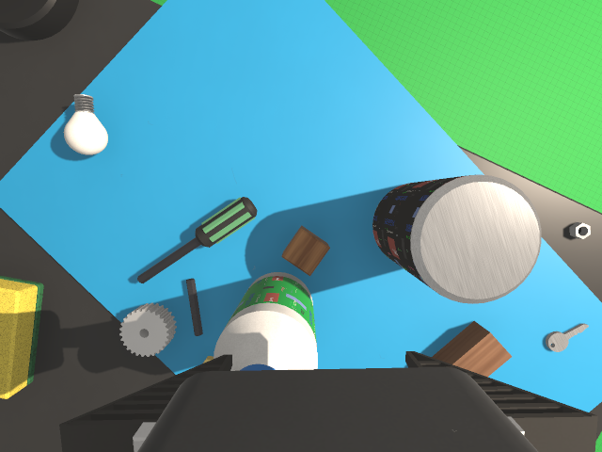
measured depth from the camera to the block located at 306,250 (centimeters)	26.2
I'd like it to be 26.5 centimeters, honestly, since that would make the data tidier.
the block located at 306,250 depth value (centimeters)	26.2
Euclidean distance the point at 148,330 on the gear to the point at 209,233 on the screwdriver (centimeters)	10.3
